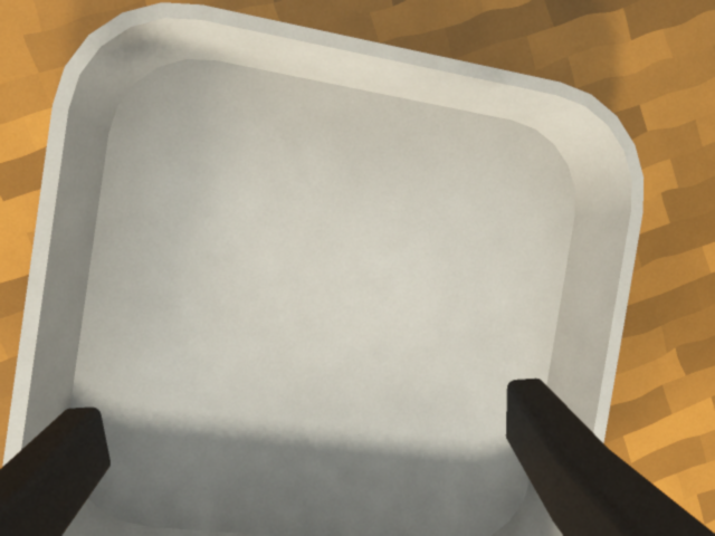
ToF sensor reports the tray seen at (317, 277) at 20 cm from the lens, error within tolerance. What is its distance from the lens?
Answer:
20 cm.
